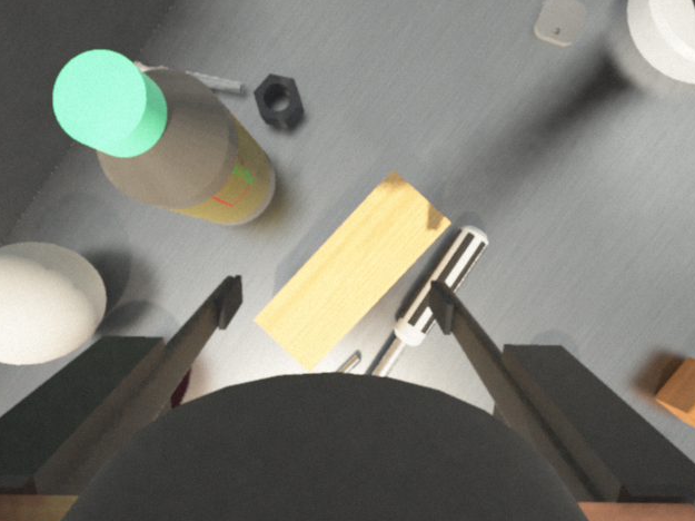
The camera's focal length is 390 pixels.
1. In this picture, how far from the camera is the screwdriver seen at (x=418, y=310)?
221 mm, roughly.
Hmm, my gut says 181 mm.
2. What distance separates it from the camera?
Its depth is about 221 mm.
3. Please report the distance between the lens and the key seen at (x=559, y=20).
234 mm, roughly.
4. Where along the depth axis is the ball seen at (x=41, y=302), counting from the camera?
The ball seen at (x=41, y=302) sits about 190 mm away.
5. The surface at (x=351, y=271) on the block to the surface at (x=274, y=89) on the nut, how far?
My estimate is 124 mm.
